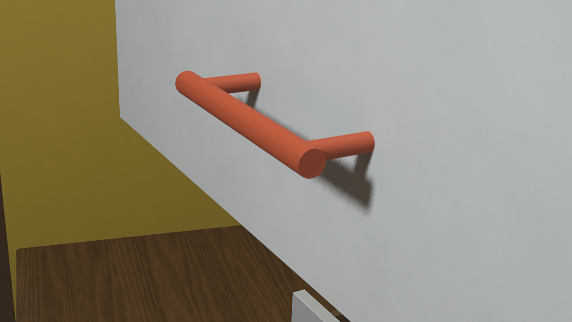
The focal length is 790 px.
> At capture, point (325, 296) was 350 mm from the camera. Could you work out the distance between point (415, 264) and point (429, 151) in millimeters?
Straight line: 44 mm.
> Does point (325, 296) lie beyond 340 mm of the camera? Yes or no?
yes
